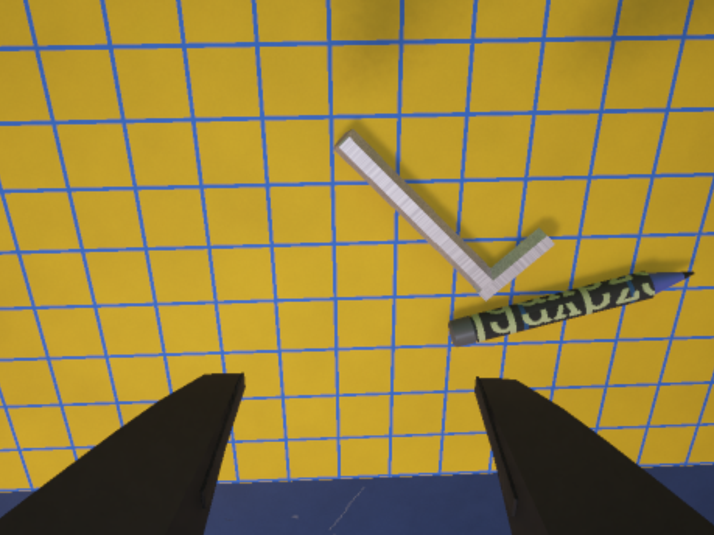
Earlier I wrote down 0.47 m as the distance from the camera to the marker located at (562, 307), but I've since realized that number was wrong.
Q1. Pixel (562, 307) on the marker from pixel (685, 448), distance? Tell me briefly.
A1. approx 0.116 m

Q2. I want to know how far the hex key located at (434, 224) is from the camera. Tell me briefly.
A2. That's 0.203 m.

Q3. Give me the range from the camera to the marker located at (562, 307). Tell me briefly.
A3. The marker located at (562, 307) sits about 0.219 m away.

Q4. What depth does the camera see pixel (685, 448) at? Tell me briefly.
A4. Its depth is about 0.268 m.

